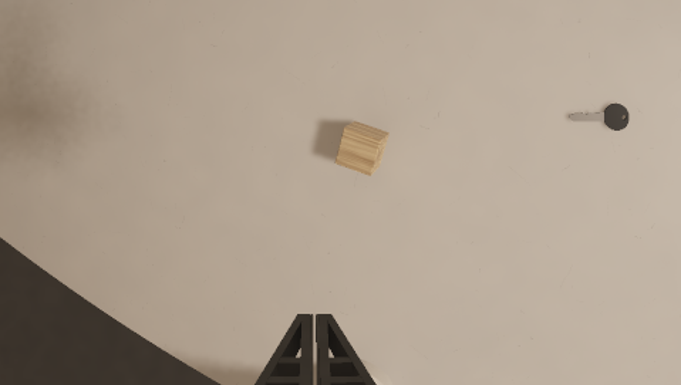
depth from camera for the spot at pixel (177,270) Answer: 54.4 cm
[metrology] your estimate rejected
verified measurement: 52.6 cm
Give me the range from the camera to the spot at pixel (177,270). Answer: 52.6 cm
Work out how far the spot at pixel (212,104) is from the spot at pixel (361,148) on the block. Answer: 16.1 cm
